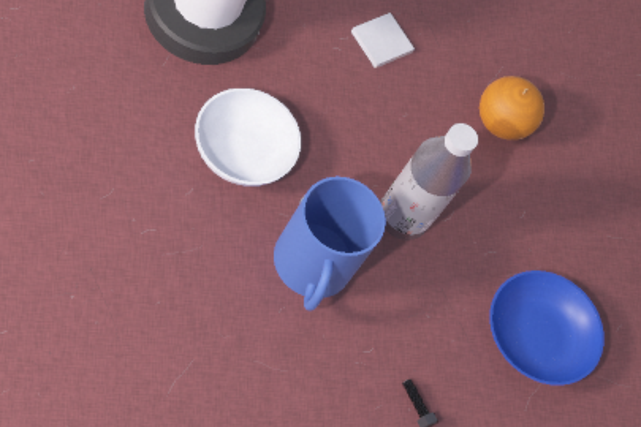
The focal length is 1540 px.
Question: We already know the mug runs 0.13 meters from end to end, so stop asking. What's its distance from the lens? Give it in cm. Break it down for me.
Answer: Real size = 13.0 cm (given)
Endpoints: (290, 287), (365, 187)
Apparent size = sqrt((365 - 290)^2 + (287 - 187)^2) = 125 px
Depth = focal length * real size / apparent size = 1540 * 13.0 / 125 = 160.2 cm
